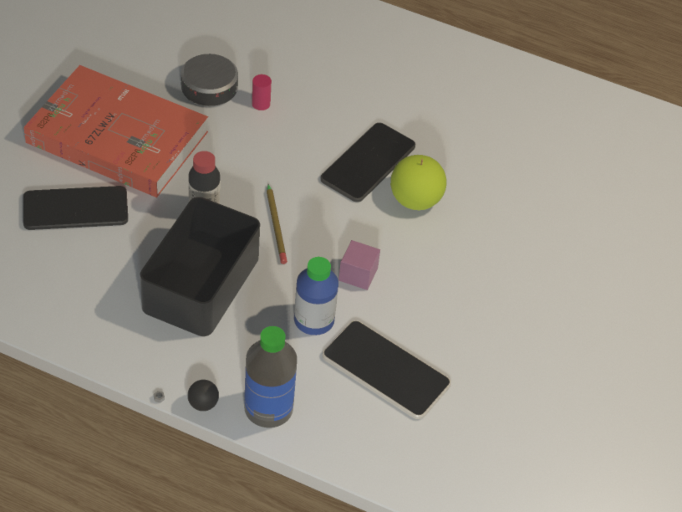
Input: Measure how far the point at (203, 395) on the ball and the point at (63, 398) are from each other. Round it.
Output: 0.9 m
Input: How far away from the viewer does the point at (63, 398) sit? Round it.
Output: 2.7 m
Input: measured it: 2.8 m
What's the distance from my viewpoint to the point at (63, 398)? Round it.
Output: 2.8 m
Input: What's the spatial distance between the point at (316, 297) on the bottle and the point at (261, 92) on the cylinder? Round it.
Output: 0.4 m
